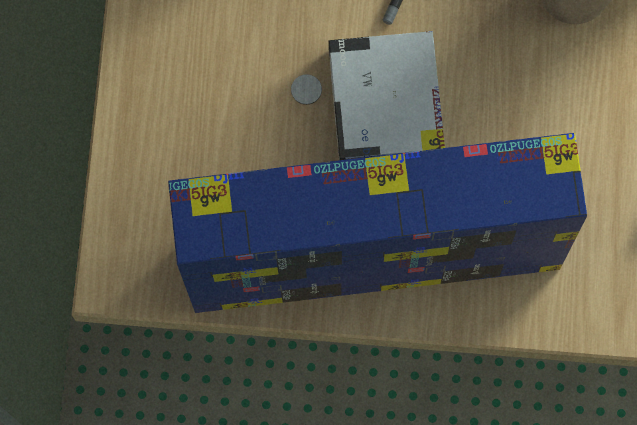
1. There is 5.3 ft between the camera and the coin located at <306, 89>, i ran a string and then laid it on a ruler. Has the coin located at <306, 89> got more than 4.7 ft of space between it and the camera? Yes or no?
Yes.
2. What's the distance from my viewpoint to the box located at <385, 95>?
5.2 ft.
